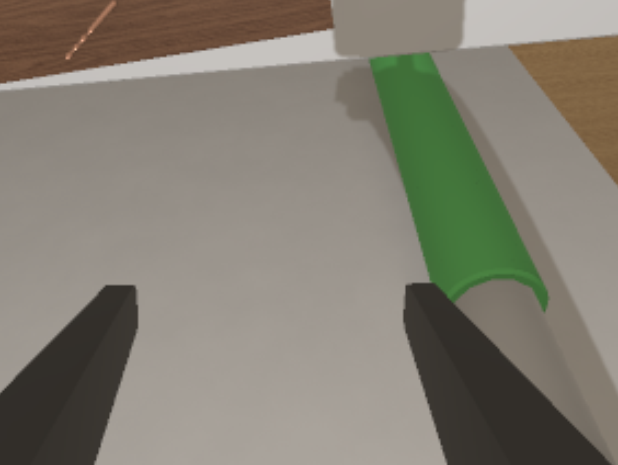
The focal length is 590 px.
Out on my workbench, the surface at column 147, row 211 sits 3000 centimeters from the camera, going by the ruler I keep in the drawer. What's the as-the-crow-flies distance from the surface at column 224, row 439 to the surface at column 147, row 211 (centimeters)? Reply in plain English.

33.5 centimeters or so.

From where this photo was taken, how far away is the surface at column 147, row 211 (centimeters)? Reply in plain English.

3000 centimeters can't be right. It looks like about 74.3 centimeters.

